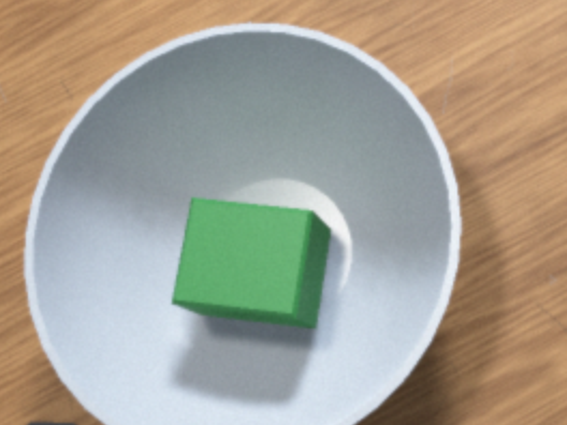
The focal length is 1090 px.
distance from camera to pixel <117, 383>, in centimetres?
39.3cm
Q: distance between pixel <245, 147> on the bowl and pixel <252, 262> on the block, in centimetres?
6.3cm
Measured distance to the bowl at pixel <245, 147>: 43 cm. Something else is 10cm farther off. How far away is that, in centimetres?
53cm
